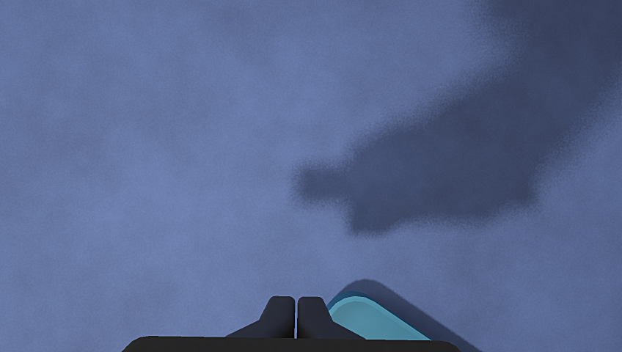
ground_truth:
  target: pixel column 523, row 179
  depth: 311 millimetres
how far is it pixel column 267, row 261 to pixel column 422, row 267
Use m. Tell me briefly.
I get 0.098 m.
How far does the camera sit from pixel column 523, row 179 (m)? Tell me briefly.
You said it's 0.311 m.
